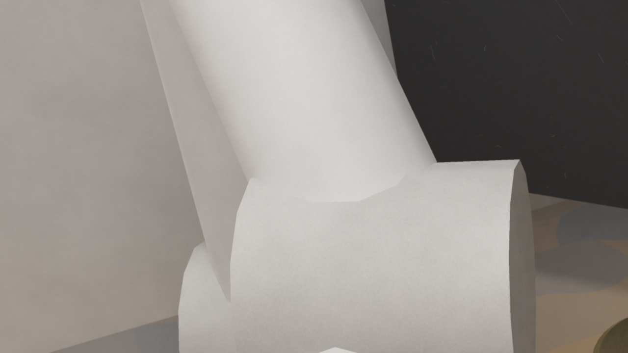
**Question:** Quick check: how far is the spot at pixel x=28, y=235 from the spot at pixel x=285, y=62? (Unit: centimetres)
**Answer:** 39 centimeters

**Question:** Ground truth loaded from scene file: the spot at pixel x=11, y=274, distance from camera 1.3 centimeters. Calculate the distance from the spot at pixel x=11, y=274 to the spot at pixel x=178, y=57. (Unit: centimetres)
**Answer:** 31 centimeters

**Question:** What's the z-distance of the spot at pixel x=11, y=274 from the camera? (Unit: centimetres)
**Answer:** I think there's been a mix-up: it looks like 86.1 centimeters, not 1.3 centimeters.

